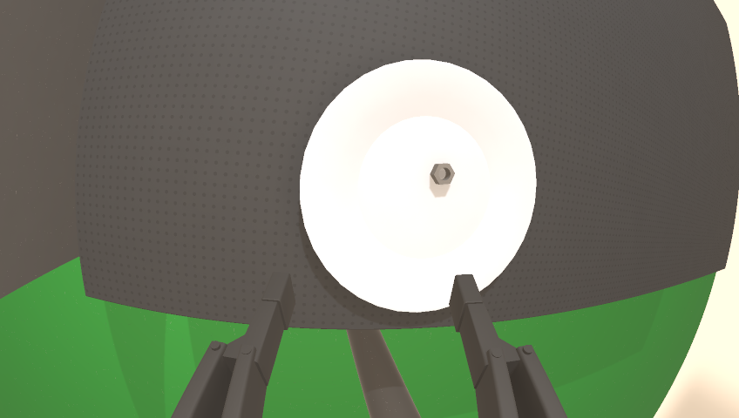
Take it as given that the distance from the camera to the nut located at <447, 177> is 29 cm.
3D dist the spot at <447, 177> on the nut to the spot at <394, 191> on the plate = 5 cm
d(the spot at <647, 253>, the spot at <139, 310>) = 146 cm
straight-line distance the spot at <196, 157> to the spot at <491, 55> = 32 cm
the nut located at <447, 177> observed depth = 29 cm
